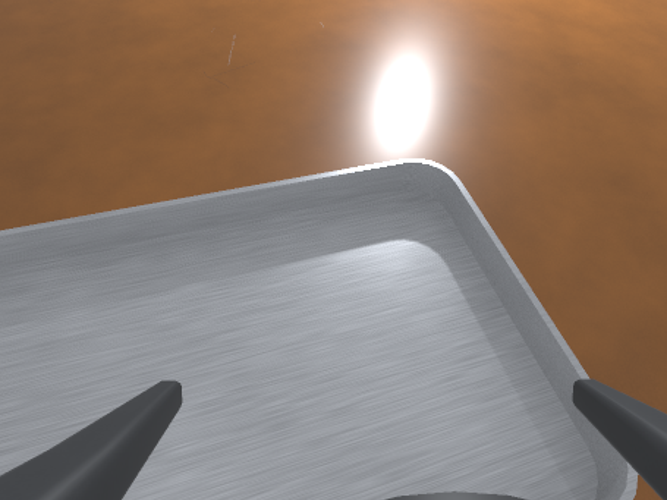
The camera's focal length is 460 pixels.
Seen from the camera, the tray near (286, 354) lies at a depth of 19.2 centimetres.
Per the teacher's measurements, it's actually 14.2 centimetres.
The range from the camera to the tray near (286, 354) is 14.2 centimetres.
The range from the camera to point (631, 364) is 14.7 centimetres.
